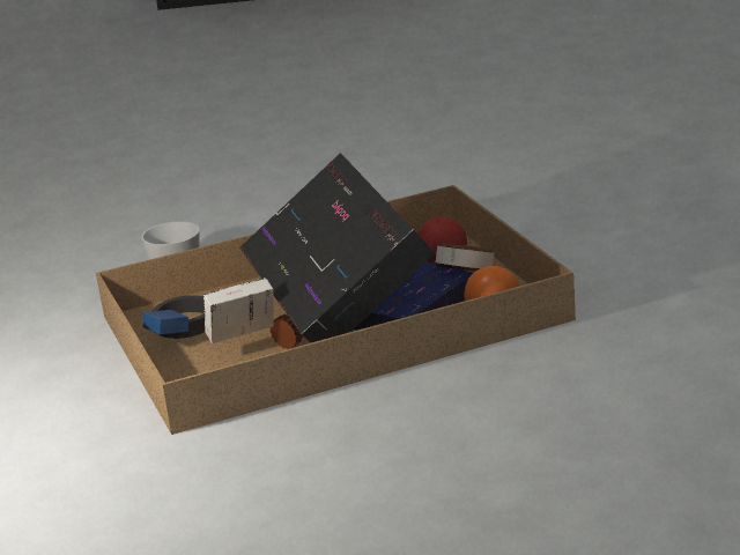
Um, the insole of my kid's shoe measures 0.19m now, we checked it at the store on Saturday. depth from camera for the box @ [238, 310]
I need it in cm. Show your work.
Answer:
Physical span: about 9.7 cm
Opposite edges: (205, 319), (272, 301)
Apparent span = sqrt((272 - 205)^2 + (319 - 301)^2) = 69 px
Focal length: about 1480 px
Depth = focal length * physical span / apparent span = 1480 * 9.7 / 69 = 208.1 cm
